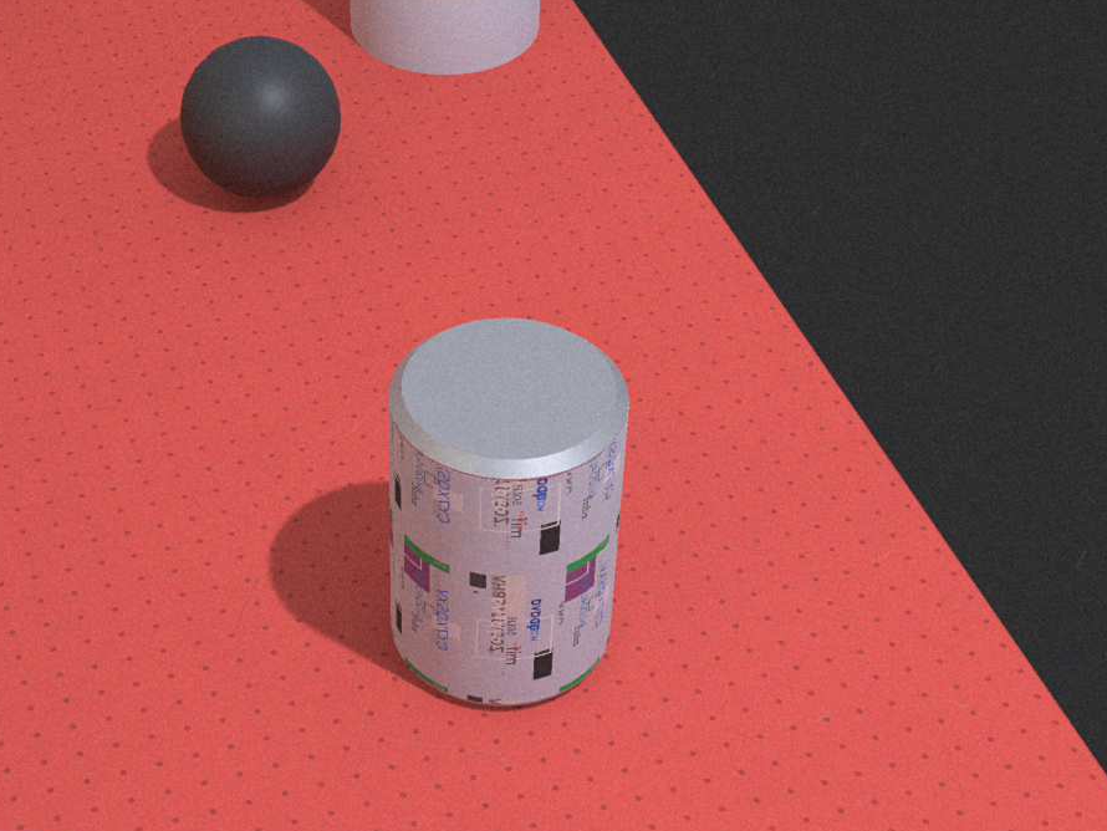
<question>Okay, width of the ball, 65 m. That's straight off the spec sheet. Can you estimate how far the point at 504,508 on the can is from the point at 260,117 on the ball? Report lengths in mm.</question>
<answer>Around 284 mm.</answer>
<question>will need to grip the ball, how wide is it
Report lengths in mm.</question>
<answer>That 65 m doesn't fit this picture. I'd estimate 65 mm.</answer>
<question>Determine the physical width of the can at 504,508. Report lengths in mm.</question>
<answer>Around 72 mm.</answer>
